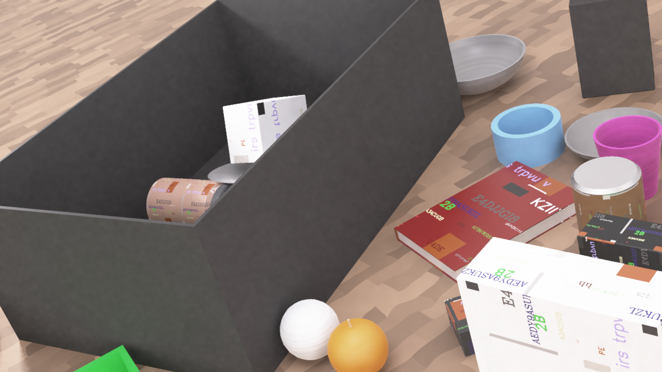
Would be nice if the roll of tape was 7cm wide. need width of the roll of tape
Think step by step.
Depth ≈ 126.6 cm
Endpoints: (493, 141), (562, 130)
Apparent span = √((562 − 493)² + (141 − 130)²) = 70 px
Focal length ≈ 940 px
Real span = depth × apparent span ÷ focal length = 126.6 × 70 ÷ 940 = 9.4 cm
